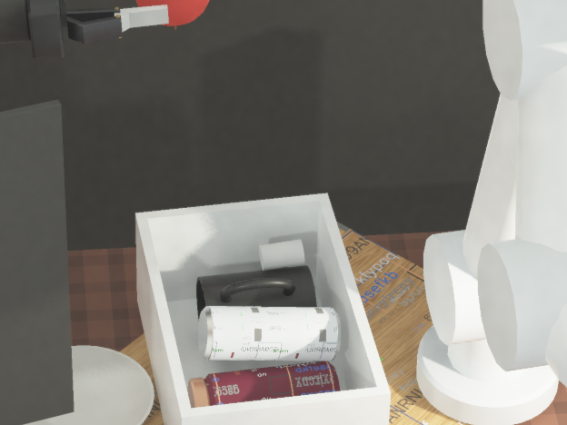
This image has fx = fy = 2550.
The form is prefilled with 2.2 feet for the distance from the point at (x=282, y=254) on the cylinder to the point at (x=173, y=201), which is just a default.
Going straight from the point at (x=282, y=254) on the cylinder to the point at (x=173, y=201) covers 1.9 feet.
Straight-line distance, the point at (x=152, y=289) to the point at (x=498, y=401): 1.2 feet.
